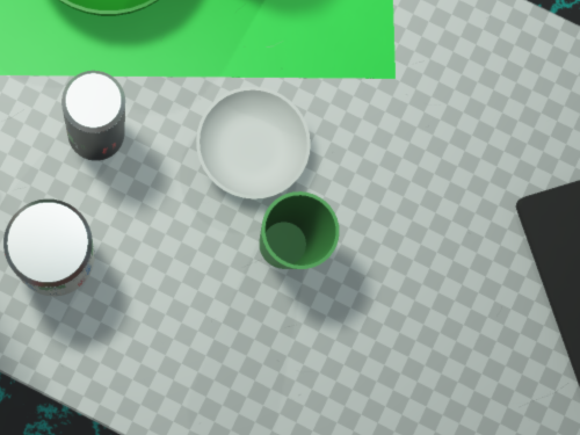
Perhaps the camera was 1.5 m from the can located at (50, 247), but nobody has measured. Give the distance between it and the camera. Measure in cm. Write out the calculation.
Physical span ≈ 7.4 cm
Edges: (10, 267), (90, 227)
Span in pixels = sqrt((90 - 10)^2 + (267 - 227)^2) = 89 px
Focal length ≈ 1200 px
Depth = focal length * physical span / span in pixels = 1200 * 7.4 / 89 = 99.8 cm
